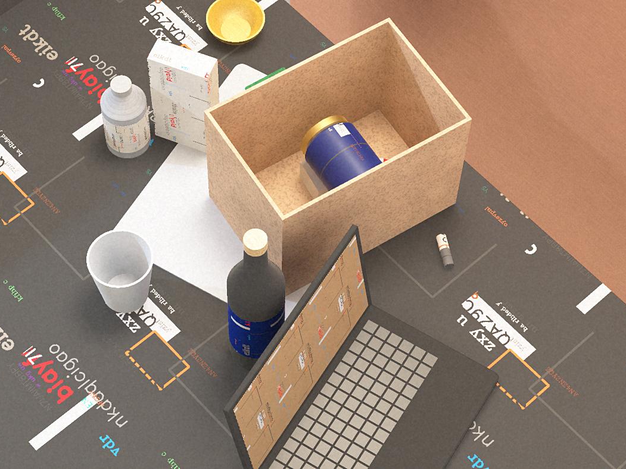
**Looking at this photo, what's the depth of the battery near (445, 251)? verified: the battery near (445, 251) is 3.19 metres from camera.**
3.19 metres

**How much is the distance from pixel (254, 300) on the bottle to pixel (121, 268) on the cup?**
0.42 metres

